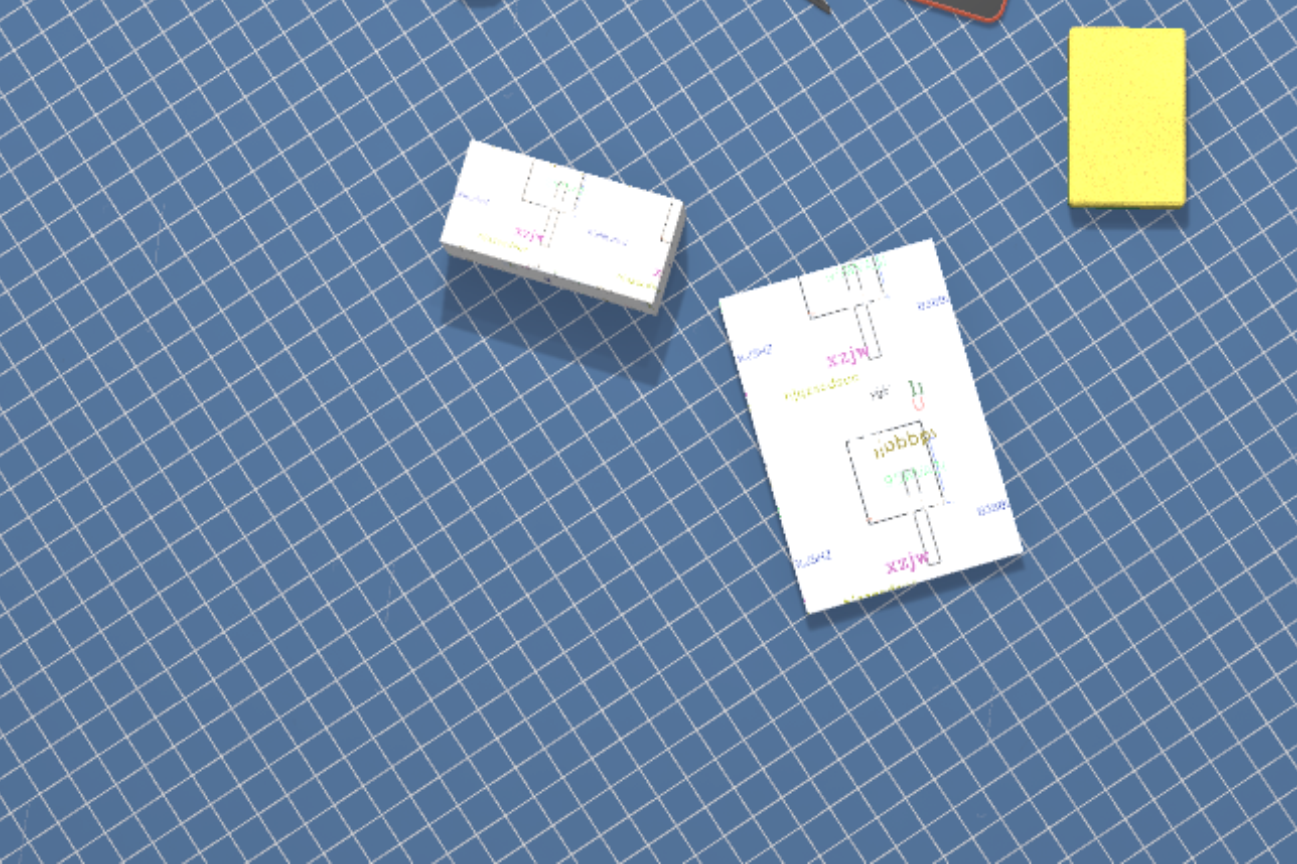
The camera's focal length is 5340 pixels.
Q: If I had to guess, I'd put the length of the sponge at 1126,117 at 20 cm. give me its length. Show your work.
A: Depth ~ 315.5 cm
Edge pixels: (1126, 29), (1126, 208)
Size in the image = 208 - 29 = 179 px
Actual size = depth * size in the image / focal length = 315.5 * 179 / 5340 = 10.6 cm
